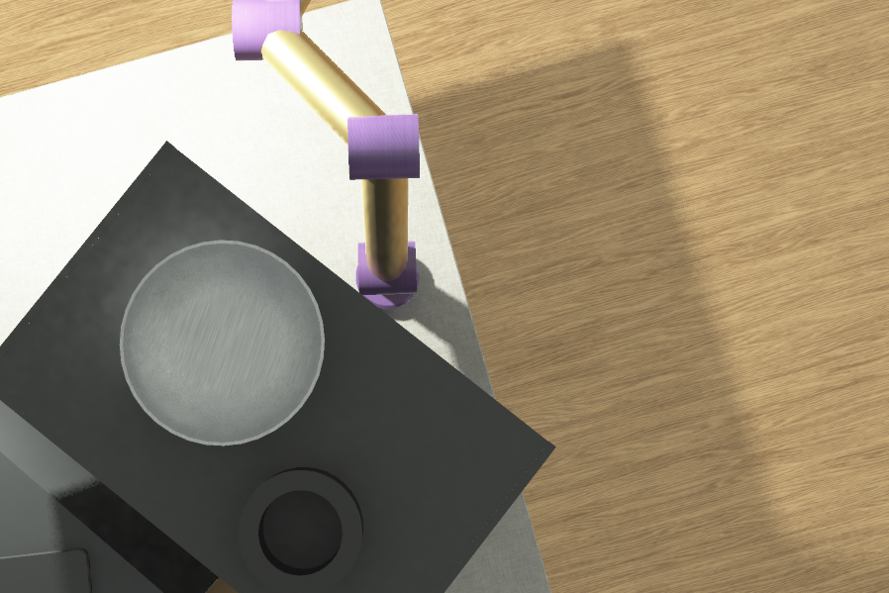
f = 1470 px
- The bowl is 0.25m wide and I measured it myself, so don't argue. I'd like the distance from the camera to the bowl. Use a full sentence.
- Measured from the camera, the bowl is 1.84m away.
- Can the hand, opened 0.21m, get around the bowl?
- no
